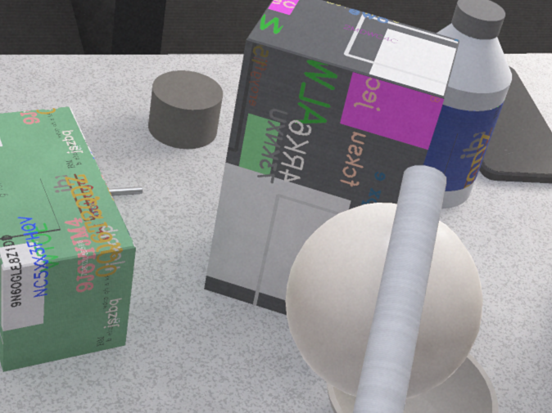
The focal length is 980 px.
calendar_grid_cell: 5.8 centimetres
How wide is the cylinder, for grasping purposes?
My estimate is 4.6 centimetres.

